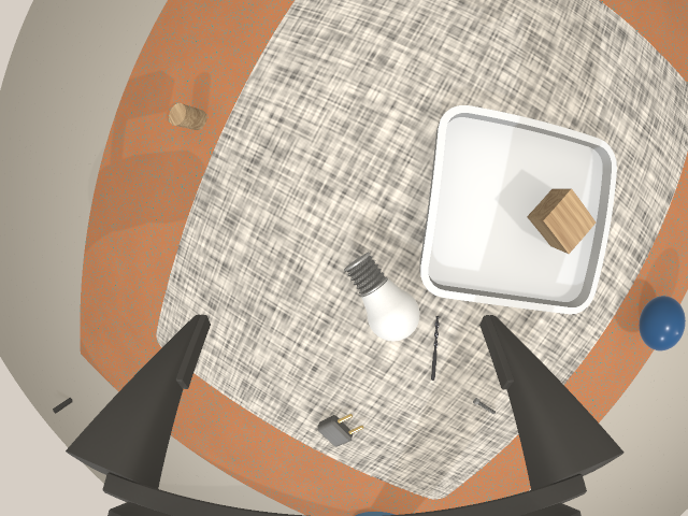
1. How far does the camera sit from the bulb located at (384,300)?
approx. 23.5 centimetres
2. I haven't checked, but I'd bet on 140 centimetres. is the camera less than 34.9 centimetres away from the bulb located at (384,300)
yes
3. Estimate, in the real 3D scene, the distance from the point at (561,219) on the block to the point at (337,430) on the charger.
approx. 28.6 centimetres
